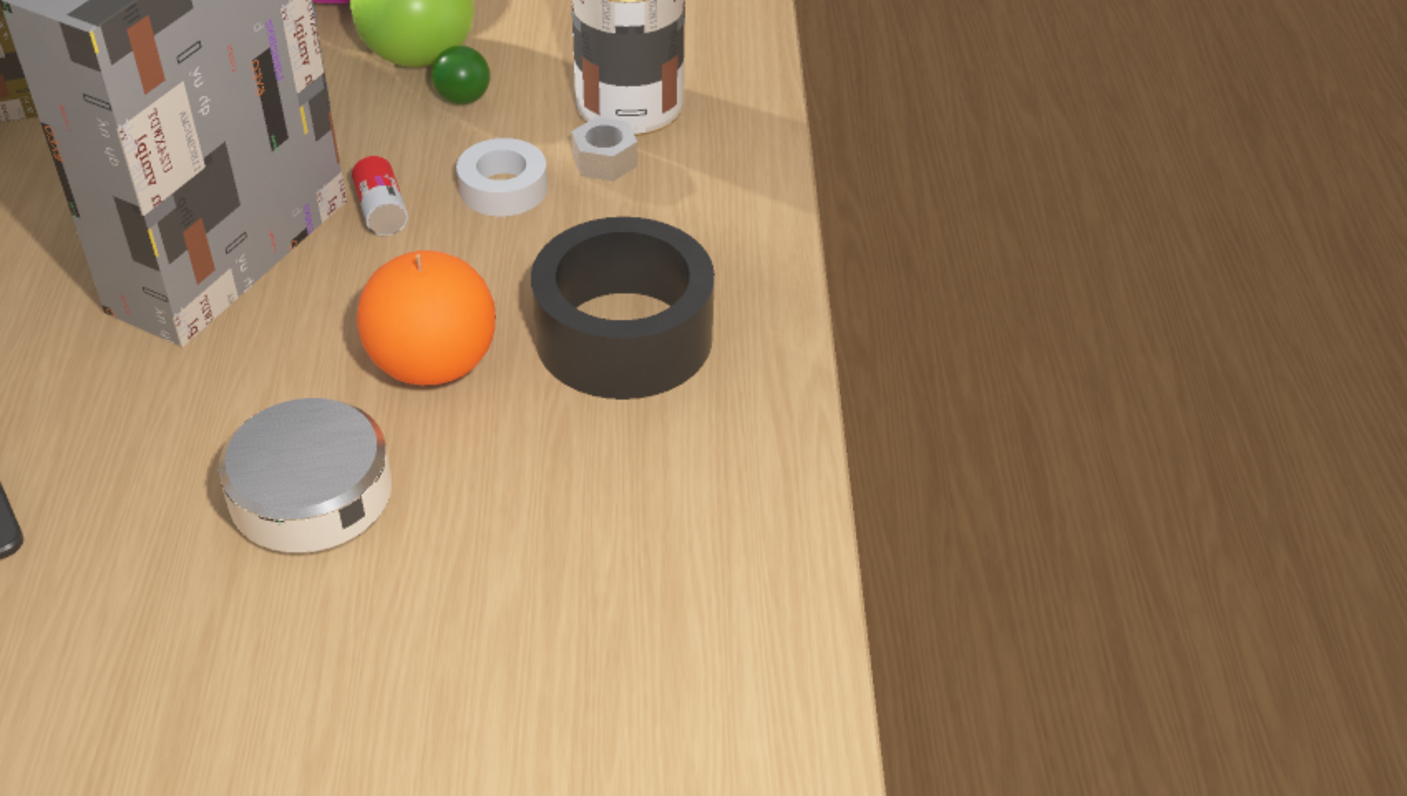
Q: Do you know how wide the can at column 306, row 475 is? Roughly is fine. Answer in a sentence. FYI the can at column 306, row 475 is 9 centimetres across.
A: The width of the can at column 306, row 475 is 9 centimetres.
